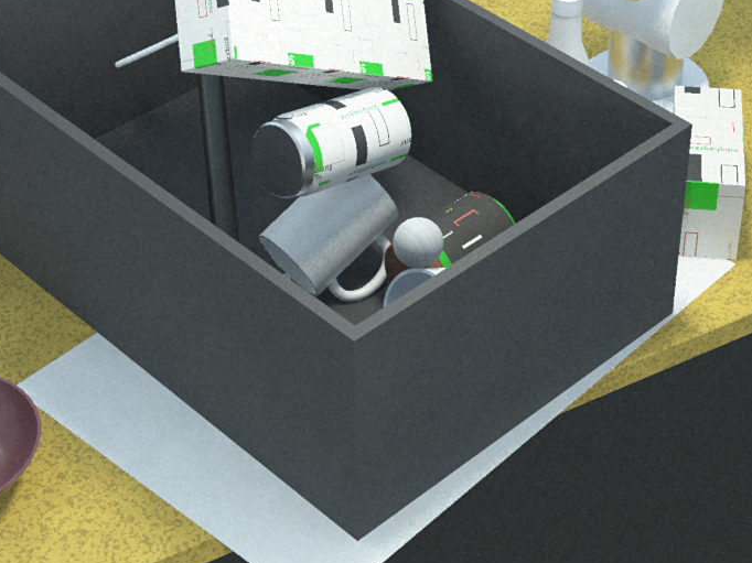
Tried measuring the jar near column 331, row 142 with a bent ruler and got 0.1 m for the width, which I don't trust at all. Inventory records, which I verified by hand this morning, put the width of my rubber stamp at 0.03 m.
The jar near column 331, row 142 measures 0.07 m across.
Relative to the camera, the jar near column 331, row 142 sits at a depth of 1.75 m.
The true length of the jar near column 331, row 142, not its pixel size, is 0.15 m.
